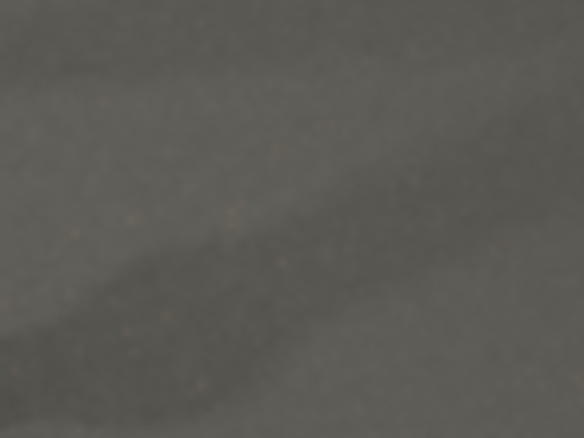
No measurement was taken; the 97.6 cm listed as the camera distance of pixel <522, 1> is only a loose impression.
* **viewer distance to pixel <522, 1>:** 123.5 cm.
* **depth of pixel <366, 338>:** 97.9 cm.
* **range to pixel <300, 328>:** 98.3 cm.
